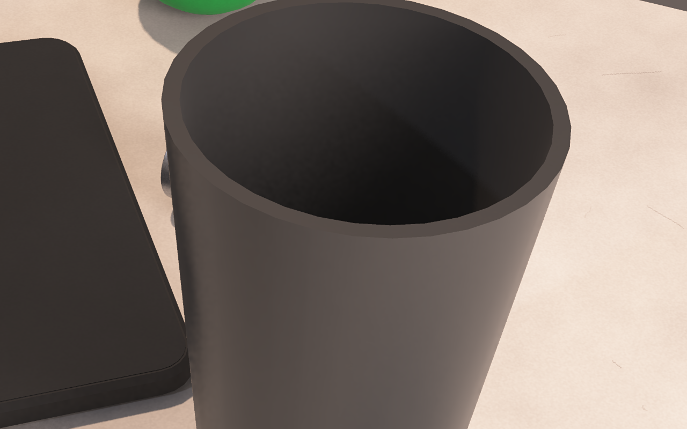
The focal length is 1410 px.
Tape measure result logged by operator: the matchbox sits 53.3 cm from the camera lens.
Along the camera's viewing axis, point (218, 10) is 44.7 cm out.
